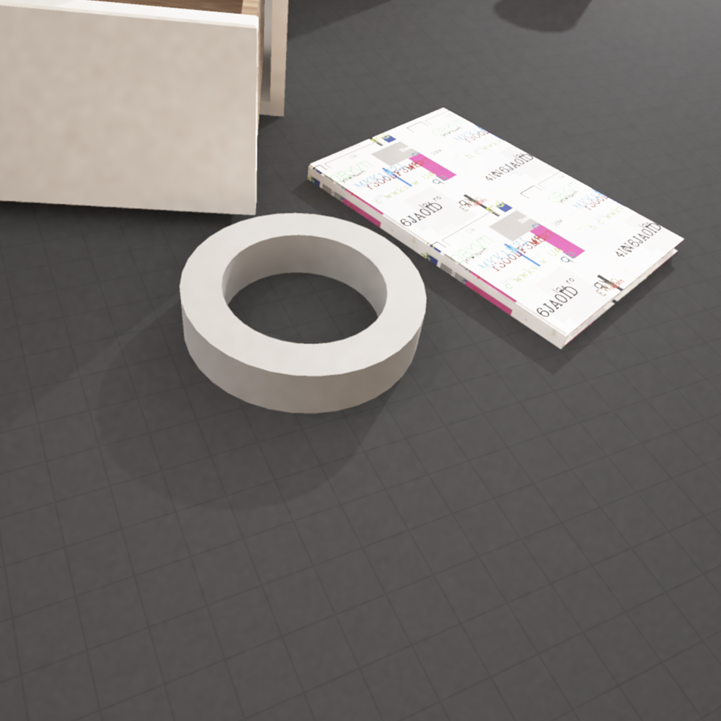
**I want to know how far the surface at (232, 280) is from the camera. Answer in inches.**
13.6

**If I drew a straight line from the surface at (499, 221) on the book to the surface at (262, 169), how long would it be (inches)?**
5.7

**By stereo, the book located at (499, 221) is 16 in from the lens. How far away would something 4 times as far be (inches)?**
64

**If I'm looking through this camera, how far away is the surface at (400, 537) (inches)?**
10.7

